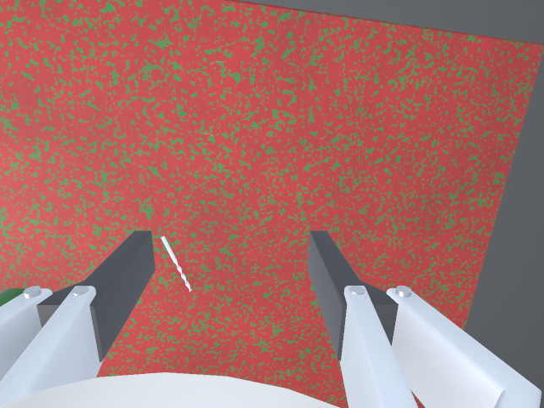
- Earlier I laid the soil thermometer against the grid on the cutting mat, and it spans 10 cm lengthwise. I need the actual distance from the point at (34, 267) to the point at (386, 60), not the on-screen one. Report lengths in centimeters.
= 34
